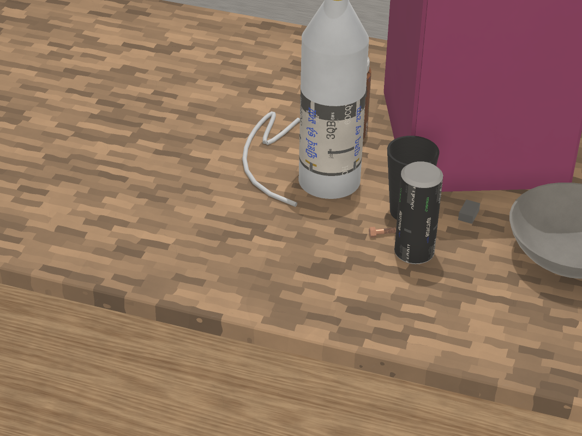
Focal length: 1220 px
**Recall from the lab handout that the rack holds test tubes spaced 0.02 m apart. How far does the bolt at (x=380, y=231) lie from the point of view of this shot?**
roughly 1.63 m

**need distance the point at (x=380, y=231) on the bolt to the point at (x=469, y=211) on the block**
roughly 0.13 m

